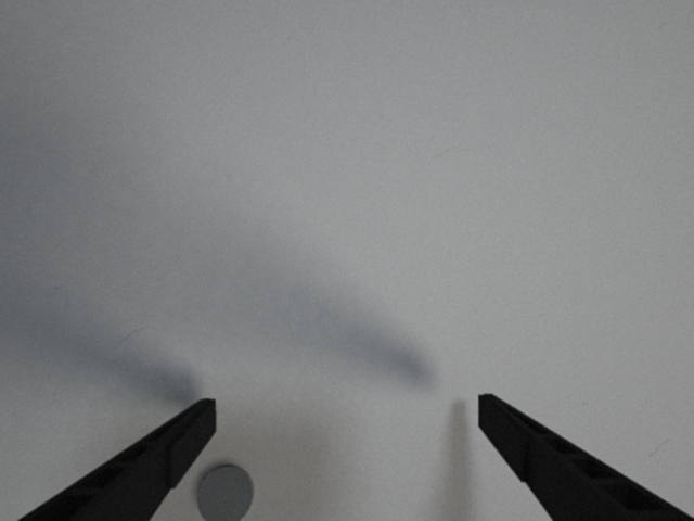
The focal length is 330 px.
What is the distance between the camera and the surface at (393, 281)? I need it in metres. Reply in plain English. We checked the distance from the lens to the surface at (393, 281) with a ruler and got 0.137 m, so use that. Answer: 0.137 m from the camera.
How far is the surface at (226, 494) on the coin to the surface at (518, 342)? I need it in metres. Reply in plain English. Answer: Straight line: 0.124 m.
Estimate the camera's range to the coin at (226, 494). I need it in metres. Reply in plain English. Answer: The depth is 0.115 m.
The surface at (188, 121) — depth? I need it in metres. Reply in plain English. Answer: That's 0.143 m.
